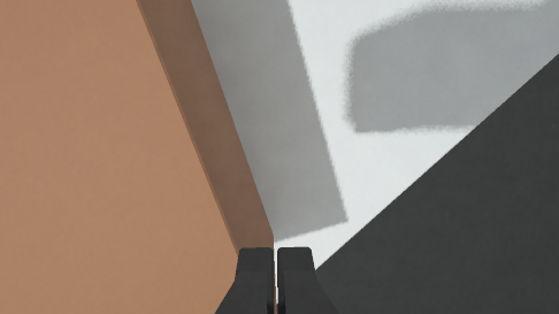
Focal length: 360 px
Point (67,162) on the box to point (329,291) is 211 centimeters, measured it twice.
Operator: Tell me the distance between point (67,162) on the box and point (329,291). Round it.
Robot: 211 centimeters
